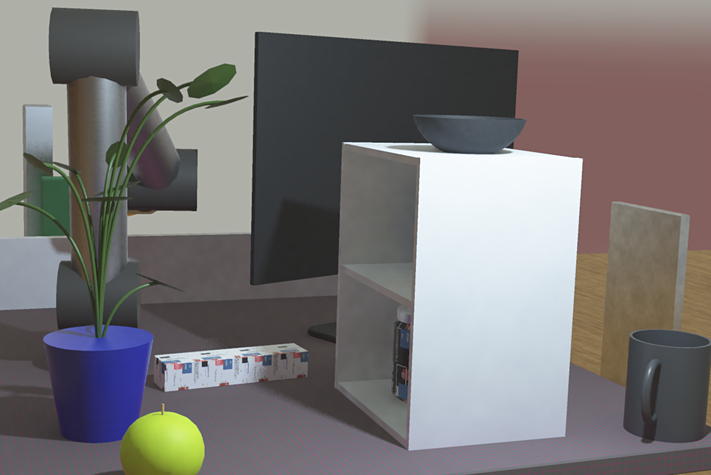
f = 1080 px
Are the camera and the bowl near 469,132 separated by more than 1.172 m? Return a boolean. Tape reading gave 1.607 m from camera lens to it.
true

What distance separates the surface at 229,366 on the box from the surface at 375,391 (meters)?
0.262 m

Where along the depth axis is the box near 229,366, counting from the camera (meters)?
1.894 m

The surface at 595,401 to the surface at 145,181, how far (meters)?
0.963 m

